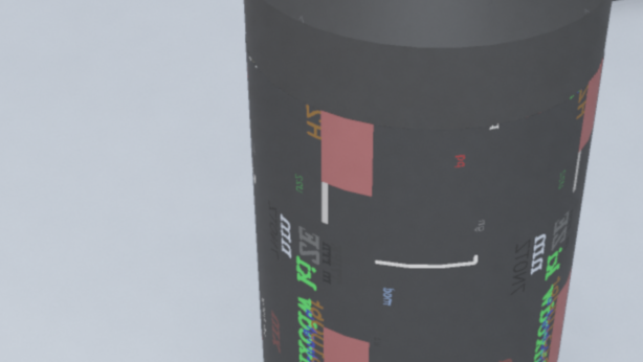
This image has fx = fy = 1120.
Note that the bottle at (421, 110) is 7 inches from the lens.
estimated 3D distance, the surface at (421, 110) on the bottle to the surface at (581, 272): 5 inches
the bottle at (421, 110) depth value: 7 inches
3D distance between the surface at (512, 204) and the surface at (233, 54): 8 inches
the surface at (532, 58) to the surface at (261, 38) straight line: 2 inches
